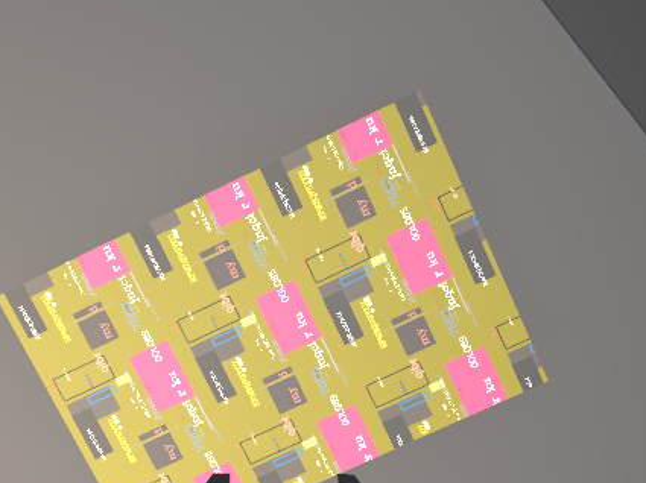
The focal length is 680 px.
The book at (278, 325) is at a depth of 354mm.
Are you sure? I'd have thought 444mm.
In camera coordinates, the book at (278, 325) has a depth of 354mm.
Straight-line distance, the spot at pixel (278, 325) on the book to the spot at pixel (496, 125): 160mm.
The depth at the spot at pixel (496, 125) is 378mm.
